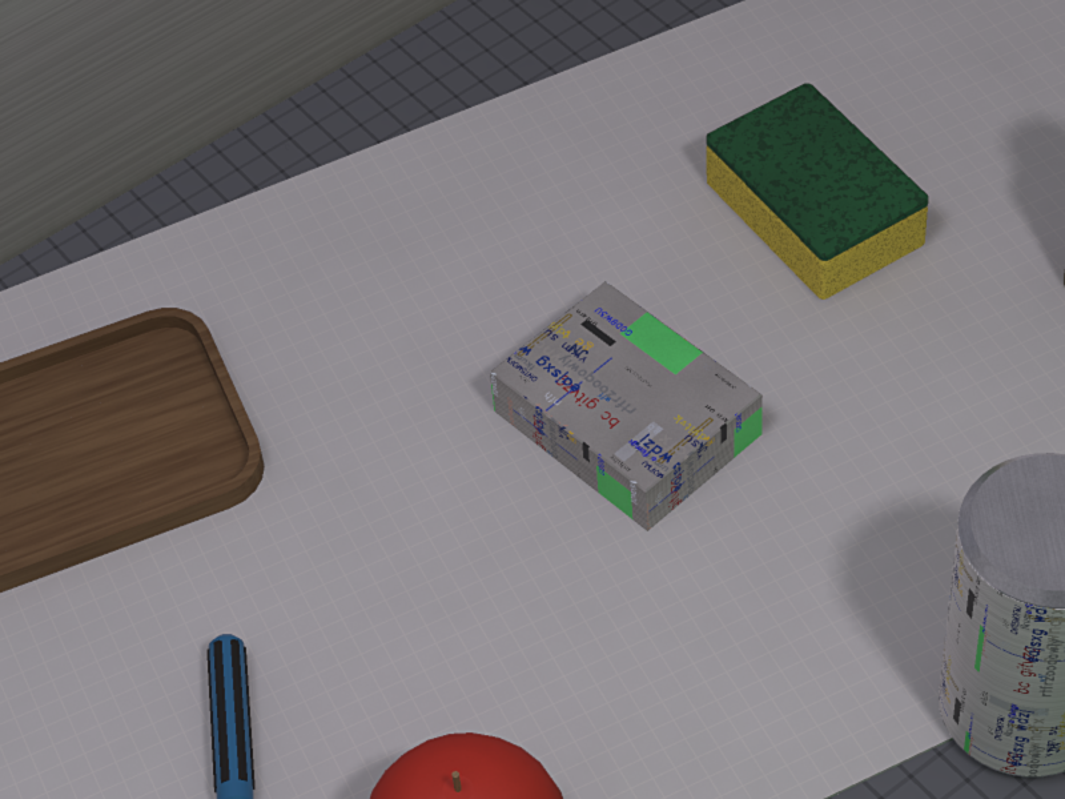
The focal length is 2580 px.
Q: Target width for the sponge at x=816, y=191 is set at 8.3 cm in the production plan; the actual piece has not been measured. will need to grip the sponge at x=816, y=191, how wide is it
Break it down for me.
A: Distance from the camera: about 113.6 cm
Endpoints: (764, 240), (866, 137)
Size in pixels = sqrt((866 - 764)^2 + (240 - 137)^2) = 145 px
Actual size = distance from the camera * size in pixels / focal length = 113.6 * 145 / 2580 = 6.4 cm
